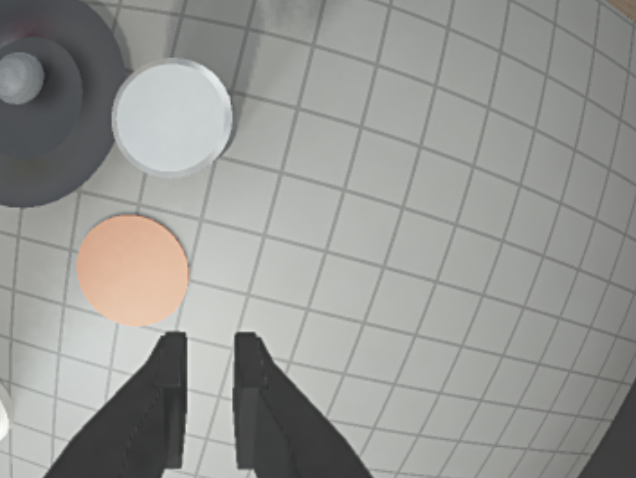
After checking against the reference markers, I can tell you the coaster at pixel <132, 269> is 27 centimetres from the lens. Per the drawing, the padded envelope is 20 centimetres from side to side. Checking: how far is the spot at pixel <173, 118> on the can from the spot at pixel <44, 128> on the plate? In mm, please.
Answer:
133
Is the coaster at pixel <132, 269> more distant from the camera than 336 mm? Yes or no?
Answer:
No
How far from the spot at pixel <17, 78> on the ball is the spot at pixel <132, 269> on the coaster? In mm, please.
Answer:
139
